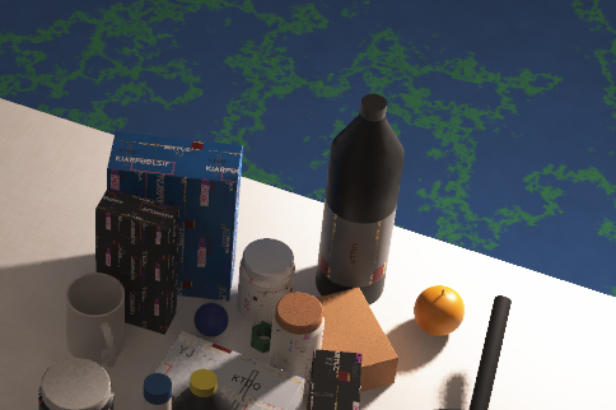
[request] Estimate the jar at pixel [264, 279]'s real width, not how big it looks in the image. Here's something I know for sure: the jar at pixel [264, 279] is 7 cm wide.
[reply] 7 cm wide.
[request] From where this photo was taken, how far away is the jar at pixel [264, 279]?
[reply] That's 250 cm.
